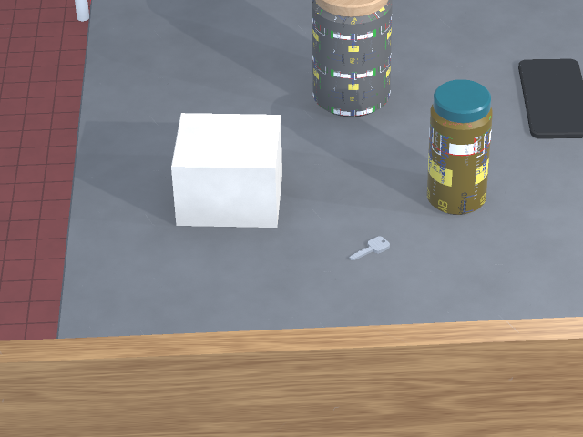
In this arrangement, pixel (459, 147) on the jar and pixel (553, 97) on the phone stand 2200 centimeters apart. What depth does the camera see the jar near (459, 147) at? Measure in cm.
160.5 centimeters.
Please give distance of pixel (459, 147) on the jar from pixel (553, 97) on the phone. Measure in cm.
Roughly 24.6 centimeters. The 2200 centimeters figure must have the wrong number or unit.
